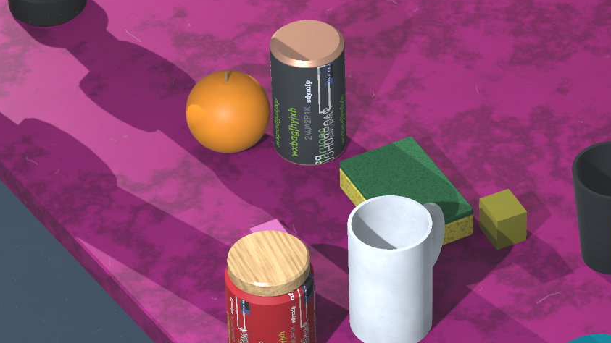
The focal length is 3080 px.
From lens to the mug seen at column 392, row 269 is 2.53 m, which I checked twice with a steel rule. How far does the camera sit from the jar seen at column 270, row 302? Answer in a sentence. The camera is separated from the jar seen at column 270, row 302 by 2.51 m.
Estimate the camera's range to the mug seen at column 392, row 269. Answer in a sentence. Seen from the camera, the mug seen at column 392, row 269 lies at a depth of 2.53 m.
